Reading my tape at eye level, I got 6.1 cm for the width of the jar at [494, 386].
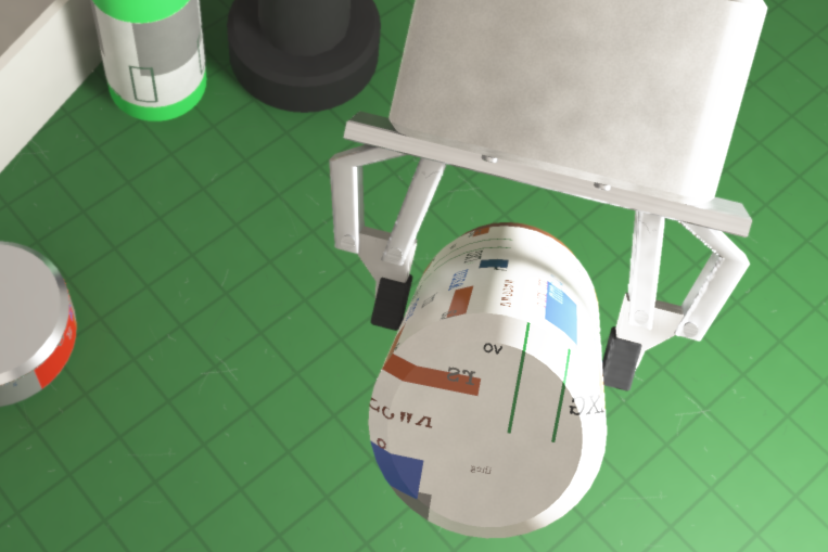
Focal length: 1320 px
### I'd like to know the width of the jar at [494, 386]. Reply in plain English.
6.1 cm wide.

